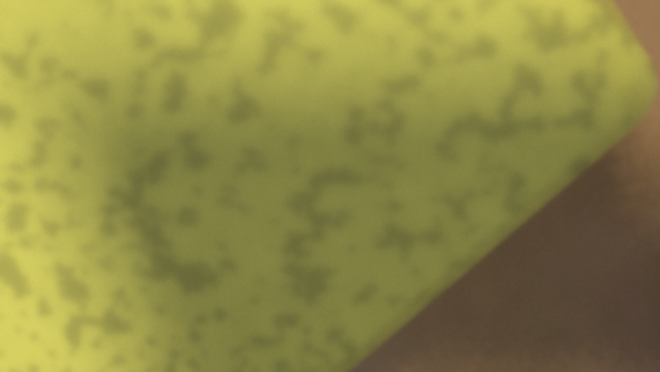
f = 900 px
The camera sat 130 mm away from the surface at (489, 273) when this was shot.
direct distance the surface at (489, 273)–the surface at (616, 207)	20 mm
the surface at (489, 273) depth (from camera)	130 mm
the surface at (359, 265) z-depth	69 mm
